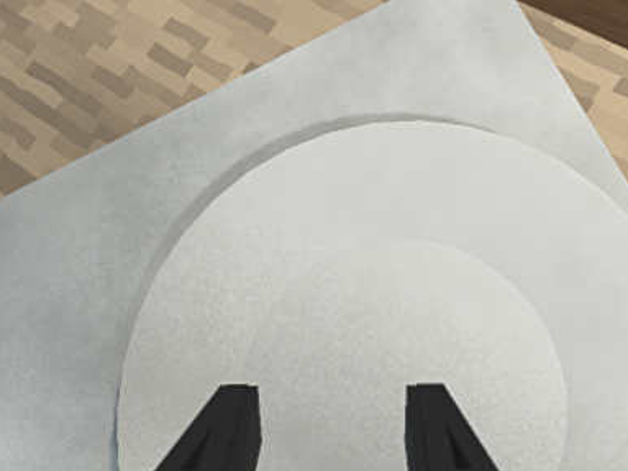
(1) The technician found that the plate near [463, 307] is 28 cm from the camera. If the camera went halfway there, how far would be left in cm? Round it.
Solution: 14
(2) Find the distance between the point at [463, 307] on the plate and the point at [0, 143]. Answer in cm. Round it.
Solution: 29
